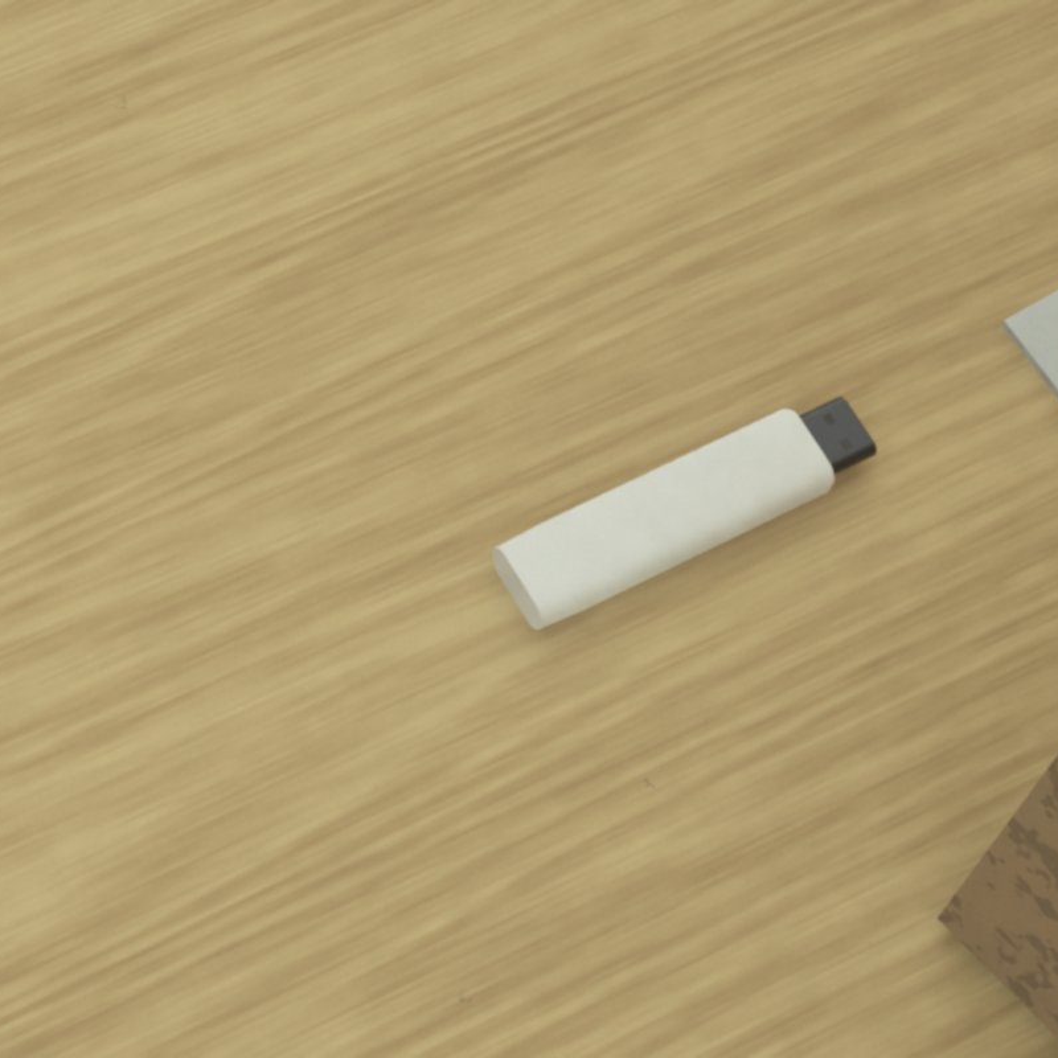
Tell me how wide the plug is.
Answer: 0.011 m
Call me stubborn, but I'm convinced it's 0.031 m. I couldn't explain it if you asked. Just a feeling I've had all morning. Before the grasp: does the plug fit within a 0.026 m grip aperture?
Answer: yes
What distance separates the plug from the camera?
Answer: 0.483 m
